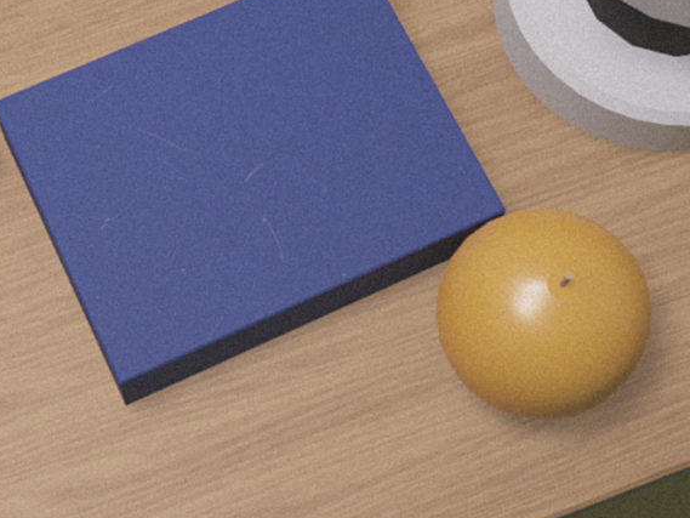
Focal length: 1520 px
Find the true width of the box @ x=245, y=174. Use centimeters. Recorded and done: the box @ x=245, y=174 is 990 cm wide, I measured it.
About 16.4 cm, going by the photo. Is 990 cm a typo?
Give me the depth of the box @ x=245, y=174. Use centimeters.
59.1 cm.
